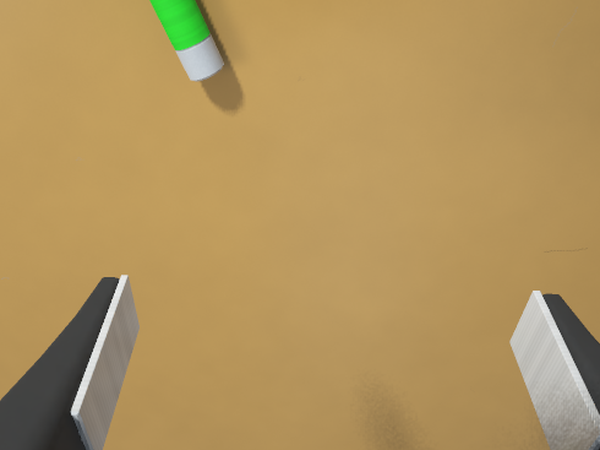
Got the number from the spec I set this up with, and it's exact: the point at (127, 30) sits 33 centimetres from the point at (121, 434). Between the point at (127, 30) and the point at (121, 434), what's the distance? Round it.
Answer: 33 centimetres
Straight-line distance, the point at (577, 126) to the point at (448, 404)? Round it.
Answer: 23 centimetres
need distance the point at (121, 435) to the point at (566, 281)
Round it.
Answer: 35 centimetres
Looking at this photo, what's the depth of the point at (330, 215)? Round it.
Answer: 30 centimetres
